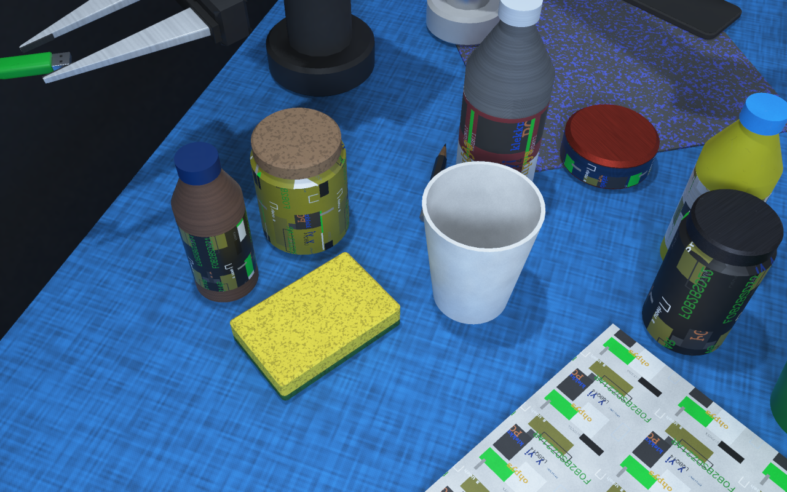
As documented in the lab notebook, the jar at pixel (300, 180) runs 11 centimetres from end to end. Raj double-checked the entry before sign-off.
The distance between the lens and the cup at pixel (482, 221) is 55.4 centimetres.
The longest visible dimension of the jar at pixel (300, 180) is 11 centimetres.
